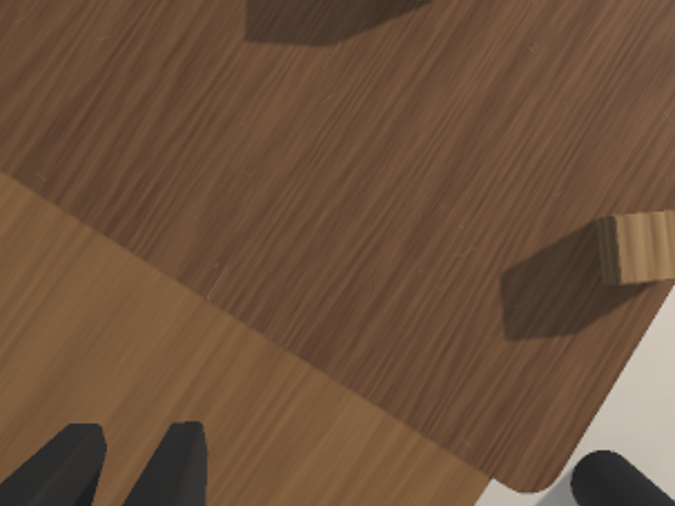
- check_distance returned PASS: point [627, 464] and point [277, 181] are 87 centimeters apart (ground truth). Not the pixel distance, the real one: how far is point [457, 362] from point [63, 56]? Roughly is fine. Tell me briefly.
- 22 centimeters
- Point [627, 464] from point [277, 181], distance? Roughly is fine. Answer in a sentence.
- It's 87 centimeters, as stated.
